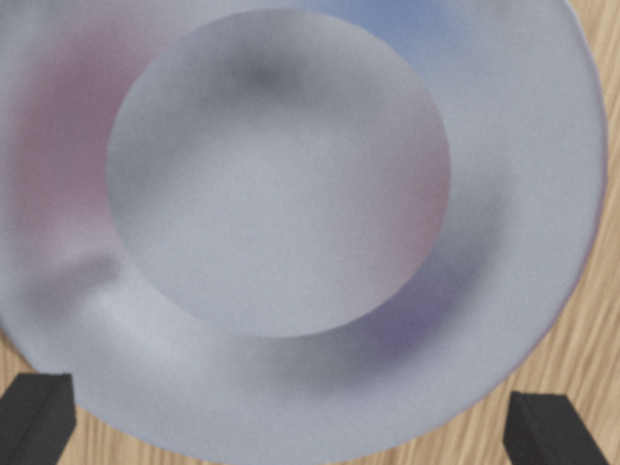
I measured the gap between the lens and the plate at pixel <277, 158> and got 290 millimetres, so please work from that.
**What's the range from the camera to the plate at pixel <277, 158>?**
290 millimetres

